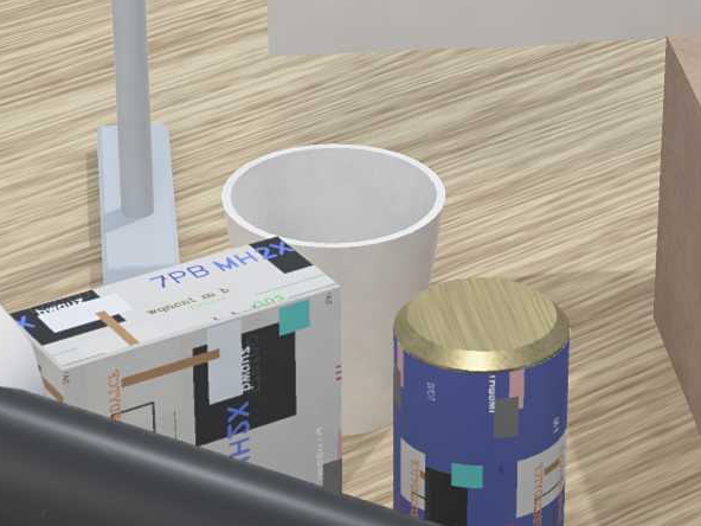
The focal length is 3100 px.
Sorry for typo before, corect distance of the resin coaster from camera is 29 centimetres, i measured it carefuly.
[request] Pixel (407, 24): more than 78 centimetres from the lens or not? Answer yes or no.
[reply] Yes
